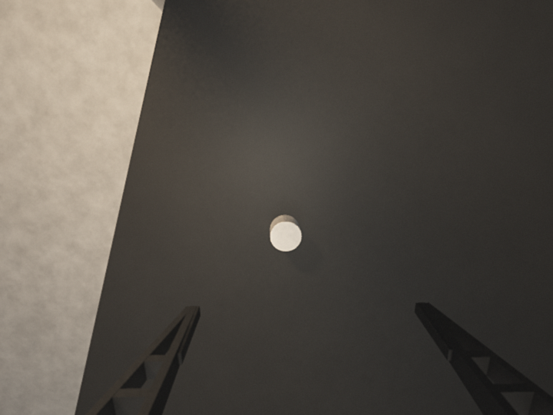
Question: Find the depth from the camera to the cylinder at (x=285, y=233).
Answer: 0.292 m

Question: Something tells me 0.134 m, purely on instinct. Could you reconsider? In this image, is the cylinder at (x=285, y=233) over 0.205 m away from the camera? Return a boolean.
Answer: true

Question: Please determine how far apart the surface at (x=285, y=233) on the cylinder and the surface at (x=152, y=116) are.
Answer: 0.159 m

